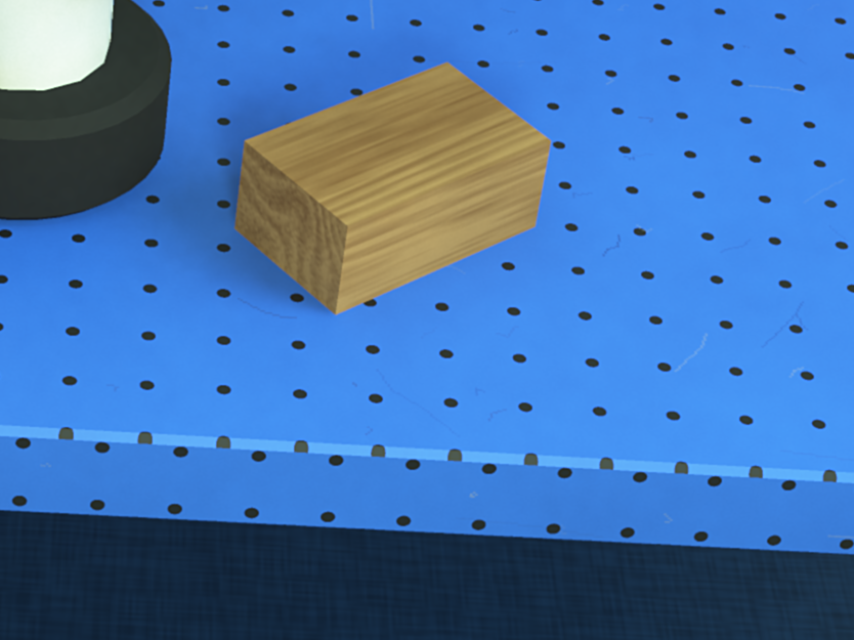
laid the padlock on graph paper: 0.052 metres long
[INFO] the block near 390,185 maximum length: 0.086 metres
